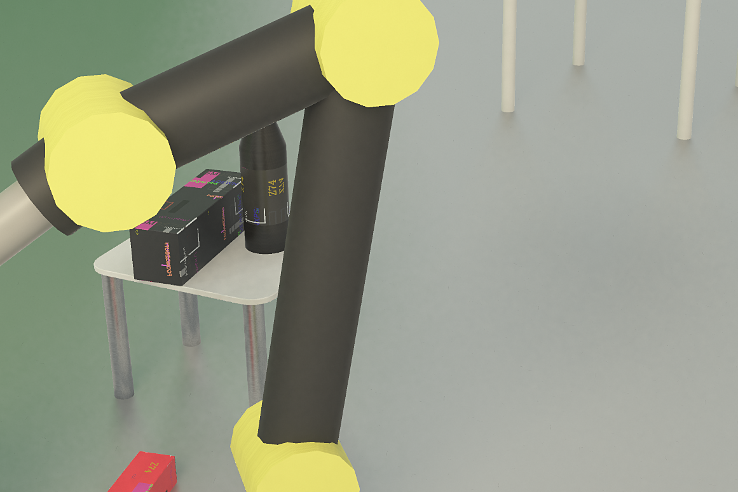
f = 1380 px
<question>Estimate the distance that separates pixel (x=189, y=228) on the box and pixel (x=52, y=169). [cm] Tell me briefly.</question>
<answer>They're about 54.6 cm apart.</answer>
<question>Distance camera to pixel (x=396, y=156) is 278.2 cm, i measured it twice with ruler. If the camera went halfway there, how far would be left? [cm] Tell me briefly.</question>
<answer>That would be 139.1 cm.</answer>
